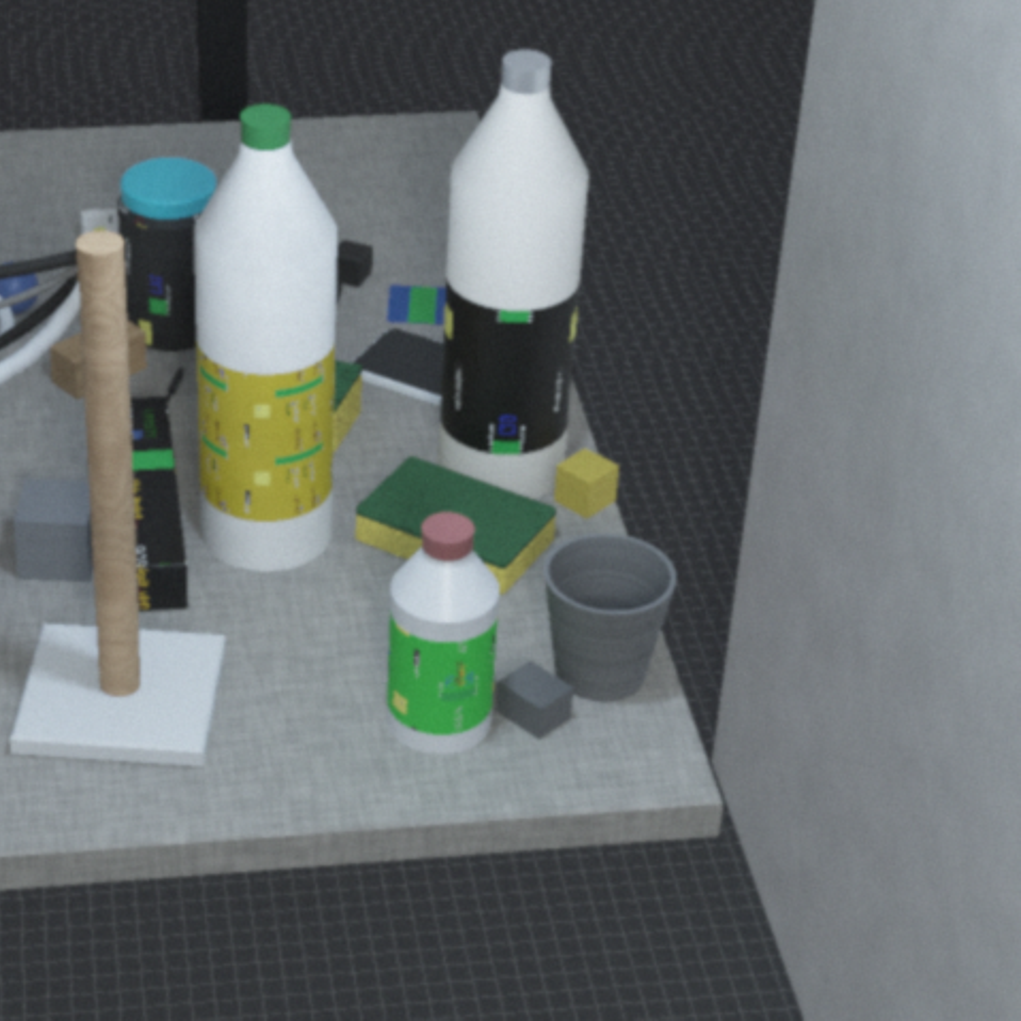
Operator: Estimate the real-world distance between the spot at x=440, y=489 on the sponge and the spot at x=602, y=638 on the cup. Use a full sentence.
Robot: Going straight from the spot at x=440, y=489 on the sponge to the spot at x=602, y=638 on the cup covers 0.22m.
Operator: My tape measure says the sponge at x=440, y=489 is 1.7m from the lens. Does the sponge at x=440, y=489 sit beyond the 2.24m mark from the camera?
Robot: no
